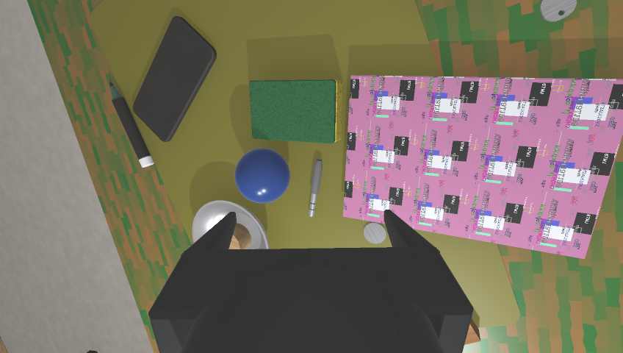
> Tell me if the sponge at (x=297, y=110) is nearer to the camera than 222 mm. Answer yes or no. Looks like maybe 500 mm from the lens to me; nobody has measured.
no
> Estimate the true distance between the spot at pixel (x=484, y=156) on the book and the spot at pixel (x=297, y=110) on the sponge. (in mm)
It's about 176 mm.
